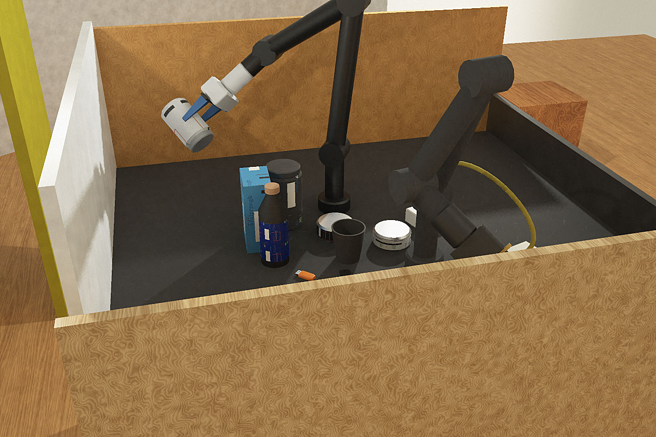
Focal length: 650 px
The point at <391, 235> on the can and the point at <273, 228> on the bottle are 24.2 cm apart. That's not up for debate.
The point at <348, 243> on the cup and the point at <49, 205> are 59.1 cm apart.
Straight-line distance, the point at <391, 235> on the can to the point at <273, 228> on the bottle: 24.2 cm.
